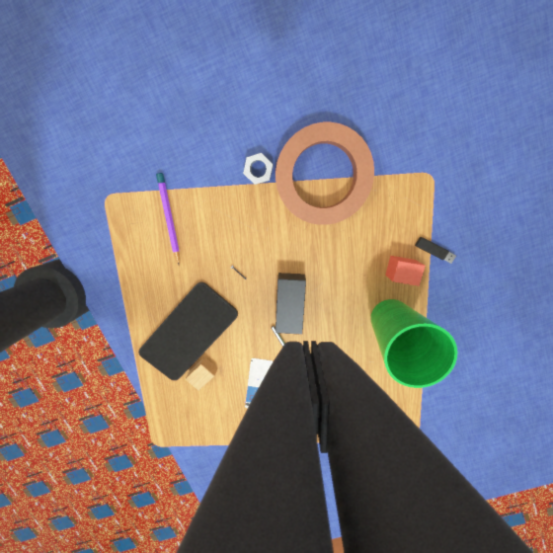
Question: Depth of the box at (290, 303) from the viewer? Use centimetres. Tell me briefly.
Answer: Somewhere near 41.7 cm.

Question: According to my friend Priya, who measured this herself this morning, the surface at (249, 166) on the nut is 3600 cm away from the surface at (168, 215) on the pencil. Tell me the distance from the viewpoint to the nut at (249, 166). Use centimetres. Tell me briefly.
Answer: Roughly 39 cm.

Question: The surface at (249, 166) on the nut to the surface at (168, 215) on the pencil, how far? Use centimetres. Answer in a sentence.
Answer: It looks closer to 12.2 cm, so I'd double-check that 3600 cm.

